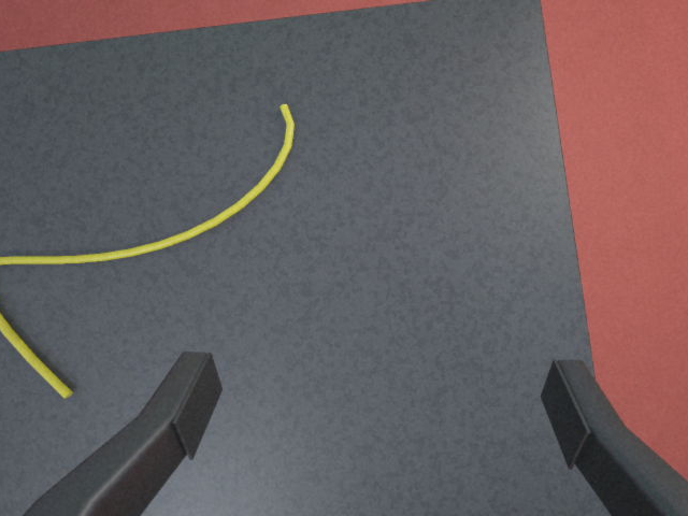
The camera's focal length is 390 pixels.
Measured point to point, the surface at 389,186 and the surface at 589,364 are 223 millimeters apart.
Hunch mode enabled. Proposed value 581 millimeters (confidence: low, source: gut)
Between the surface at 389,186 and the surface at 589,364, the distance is 223 millimeters.
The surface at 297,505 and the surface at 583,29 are 1145 millimeters apart.
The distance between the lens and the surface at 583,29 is 912 millimeters.
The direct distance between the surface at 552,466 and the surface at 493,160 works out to 258 millimeters.
